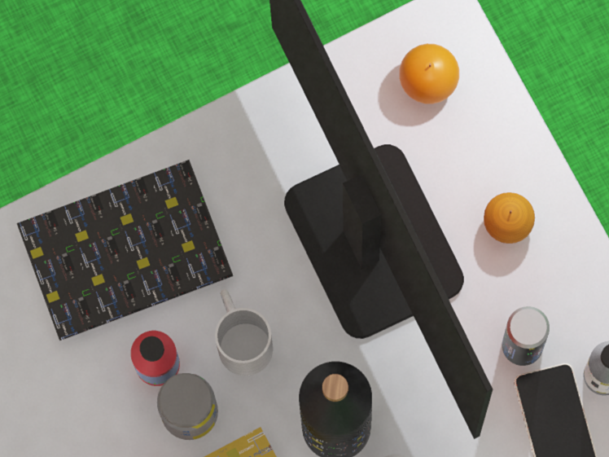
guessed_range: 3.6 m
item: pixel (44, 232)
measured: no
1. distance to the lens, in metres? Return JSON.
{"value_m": 3.88}
